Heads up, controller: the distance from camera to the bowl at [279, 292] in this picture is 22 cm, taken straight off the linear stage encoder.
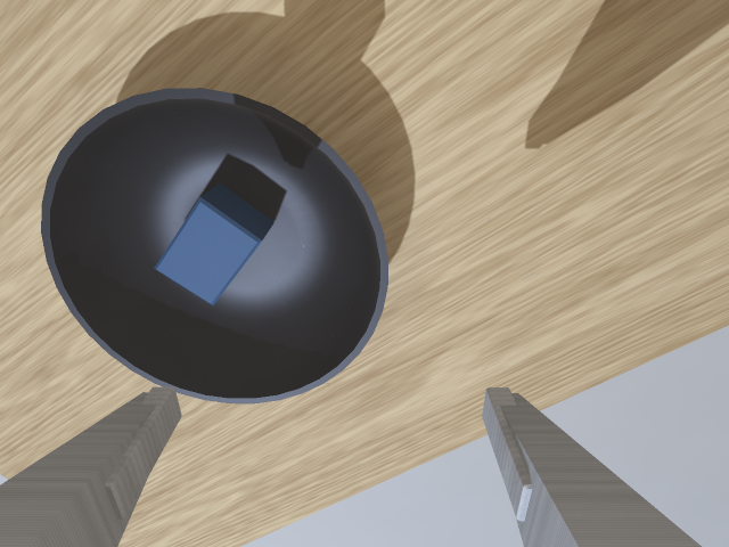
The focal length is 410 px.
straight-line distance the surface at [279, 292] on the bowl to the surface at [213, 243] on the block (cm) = 5.1
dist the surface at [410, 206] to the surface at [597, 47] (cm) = 10.2
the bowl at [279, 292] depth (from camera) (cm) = 22
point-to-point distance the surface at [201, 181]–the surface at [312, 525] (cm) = 26.8
